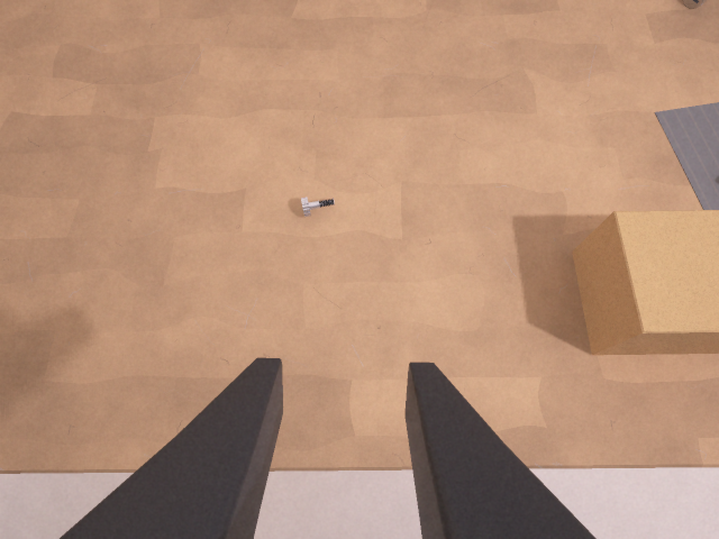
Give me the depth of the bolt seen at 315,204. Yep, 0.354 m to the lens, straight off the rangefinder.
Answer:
0.354 m
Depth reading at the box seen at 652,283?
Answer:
0.274 m
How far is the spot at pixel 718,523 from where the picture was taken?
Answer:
0.892 m
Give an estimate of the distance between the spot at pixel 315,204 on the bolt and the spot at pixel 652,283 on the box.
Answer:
0.224 m
